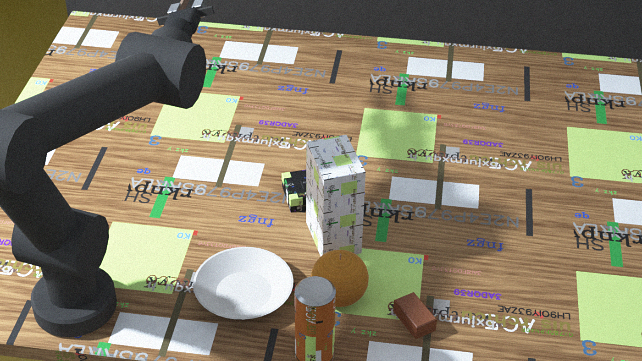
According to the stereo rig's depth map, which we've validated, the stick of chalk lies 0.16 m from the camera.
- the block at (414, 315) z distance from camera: 1.43 m.
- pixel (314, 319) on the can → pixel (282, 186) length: 0.4 m.
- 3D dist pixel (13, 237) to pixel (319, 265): 0.42 m.
